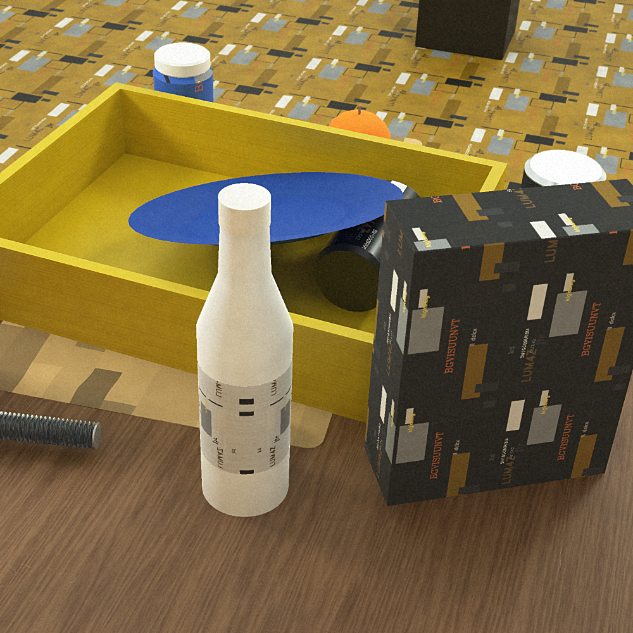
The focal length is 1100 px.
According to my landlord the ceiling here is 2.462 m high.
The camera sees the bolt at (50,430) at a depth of 0.769 m.
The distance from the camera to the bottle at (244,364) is 0.66 m.
